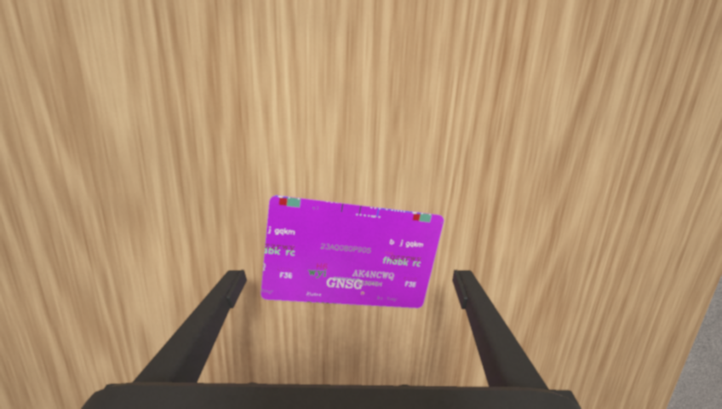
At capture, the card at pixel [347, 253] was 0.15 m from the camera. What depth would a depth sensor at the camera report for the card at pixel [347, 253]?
0.15 m.
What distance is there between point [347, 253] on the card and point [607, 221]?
Approximately 0.147 m.
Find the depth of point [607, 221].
Approximately 0.169 m.
